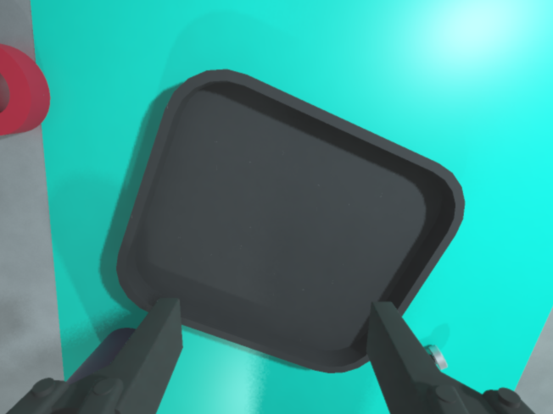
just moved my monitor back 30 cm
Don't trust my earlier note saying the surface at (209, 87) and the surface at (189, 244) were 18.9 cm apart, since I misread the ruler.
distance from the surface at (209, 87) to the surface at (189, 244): 11.8 cm
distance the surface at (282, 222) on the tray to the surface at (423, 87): 13.8 cm
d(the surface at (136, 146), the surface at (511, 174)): 27.7 cm
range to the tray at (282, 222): 24.8 cm
